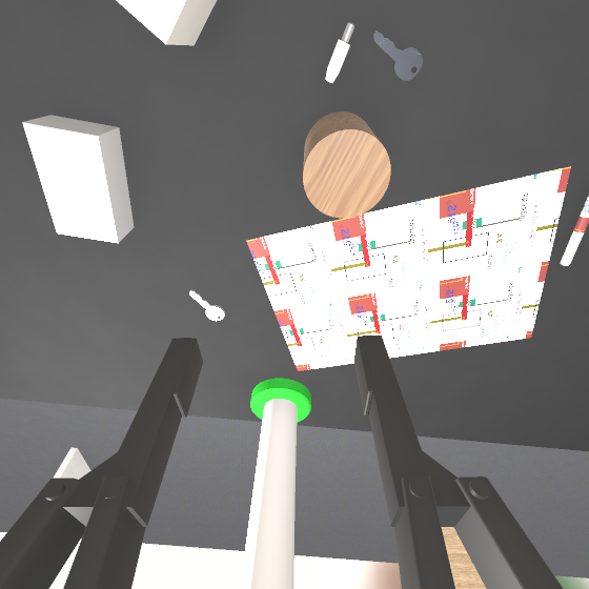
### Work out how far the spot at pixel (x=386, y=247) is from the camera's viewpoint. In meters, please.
Roughly 0.331 m

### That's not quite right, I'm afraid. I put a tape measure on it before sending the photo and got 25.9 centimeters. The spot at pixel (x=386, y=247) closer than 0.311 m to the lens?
Yes

